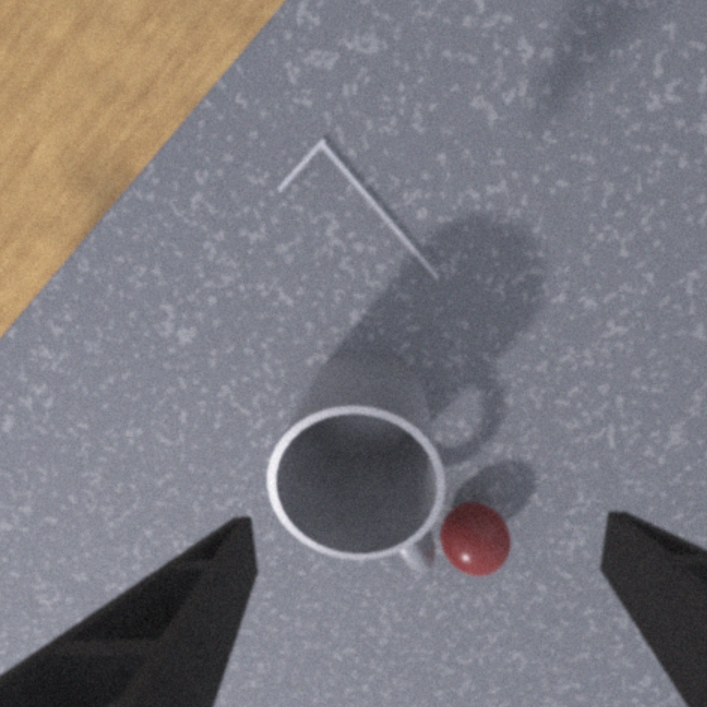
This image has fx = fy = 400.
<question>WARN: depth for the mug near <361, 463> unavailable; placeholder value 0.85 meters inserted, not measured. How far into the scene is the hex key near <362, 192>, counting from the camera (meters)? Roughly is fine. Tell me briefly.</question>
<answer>Around 0.2 meters.</answer>
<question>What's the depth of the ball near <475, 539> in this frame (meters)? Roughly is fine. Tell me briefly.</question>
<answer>The ball near <475, 539> sits about 0.21 meters away.</answer>
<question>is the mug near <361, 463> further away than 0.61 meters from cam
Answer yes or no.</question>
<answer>no</answer>
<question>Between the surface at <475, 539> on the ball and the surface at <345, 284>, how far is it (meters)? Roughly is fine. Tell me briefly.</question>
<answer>Looks like 0.15 meters.</answer>
